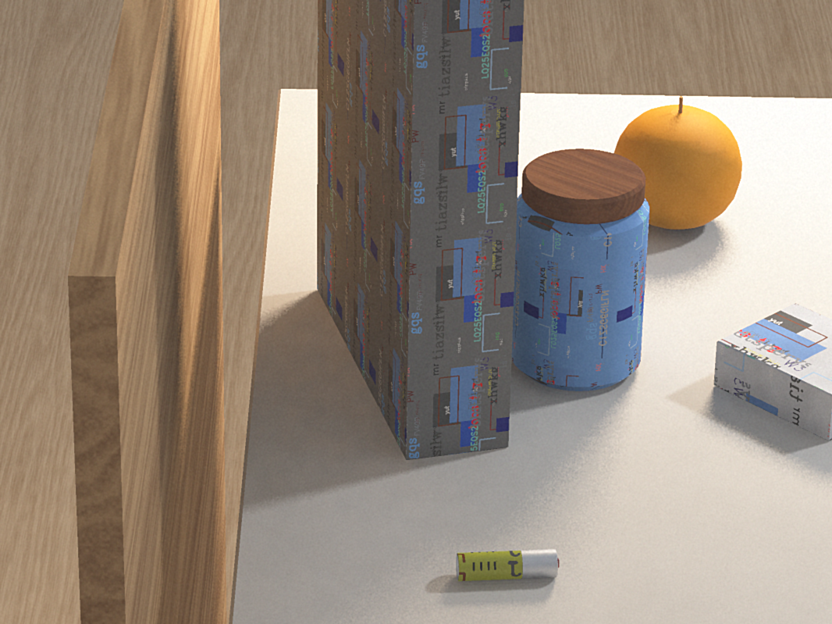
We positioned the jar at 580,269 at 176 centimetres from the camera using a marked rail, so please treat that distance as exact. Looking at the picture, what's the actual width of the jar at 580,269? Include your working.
Depth = 176.0 cm (given)
Endpoints: (515, 267), (645, 272)
Apparent size = sqrt((645 - 515)^2 + (272 - 267)^2) = 130 px
Focal length ≈ 3280 px
True size = depth * apparent size / focal length = 176.0 * 130 / 3280 = 7.0 cm
